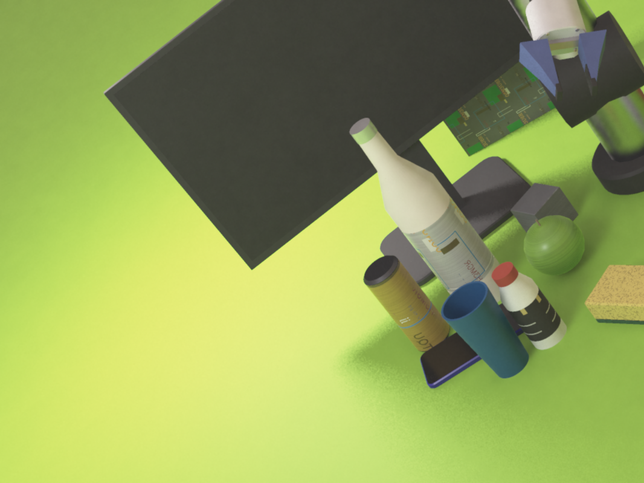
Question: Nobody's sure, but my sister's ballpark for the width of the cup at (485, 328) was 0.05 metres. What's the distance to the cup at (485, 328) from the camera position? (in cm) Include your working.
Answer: Actual size: about 5.6 cm
Edge pixels: (470, 347), (504, 315)
Apparent size = sqrt((504 - 470)^2 + (347 - 315)^2) = 47 px
Focal length: about 1760 px
Depth = focal length * actual size / apparent size = 1760 * 5.6 / 47 = 209.7 cm
